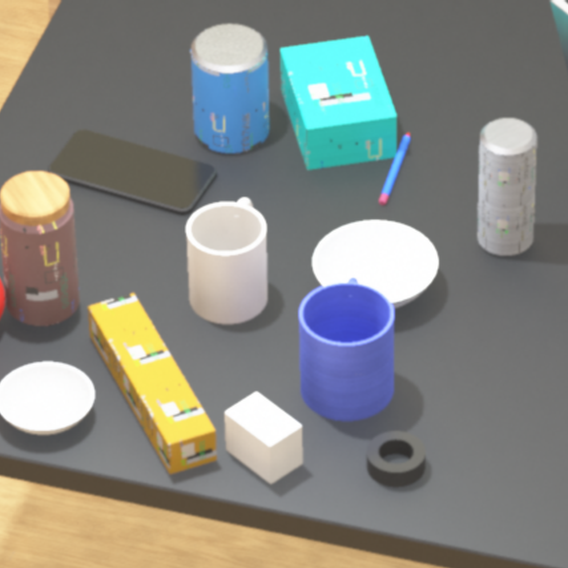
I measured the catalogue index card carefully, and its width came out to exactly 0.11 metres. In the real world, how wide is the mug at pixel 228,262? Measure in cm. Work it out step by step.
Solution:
Depth: about 379.3 cm
Endpoints: (188, 262), (265, 259)
Size in the image = sqrt((265 - 188)^2 + (262 - 259)^2) = 77 px
Focal length: about 4070 px
Actual size = depth * size in the image / focal length = 379.3 * 77 / 4070 = 7.2 cm
